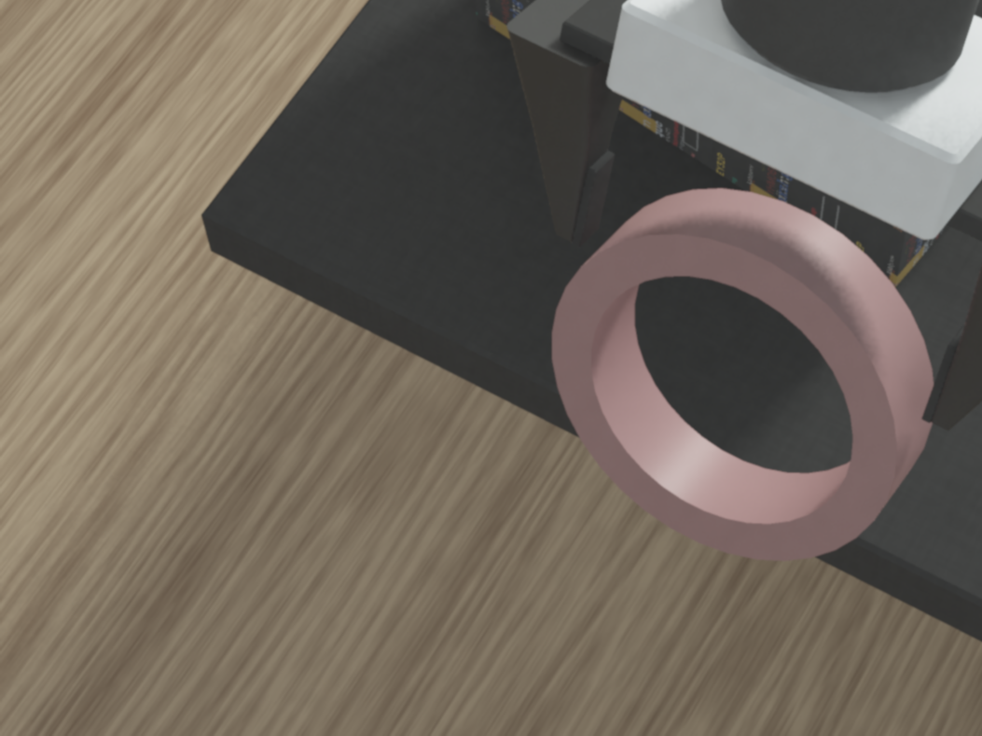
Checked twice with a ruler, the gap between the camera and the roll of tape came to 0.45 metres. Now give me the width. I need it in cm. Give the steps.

Depth ≈ 45.0 cm (given)
Opposite edges: (609, 238), (880, 509)
Apparent size = √((880 - 609)² + (509 - 238)²) = 383 px
Focal length ≈ 2420 px
Physical size = depth × apparent size / focal length = 45.0 × 383 / 2420 = 7.1 cm
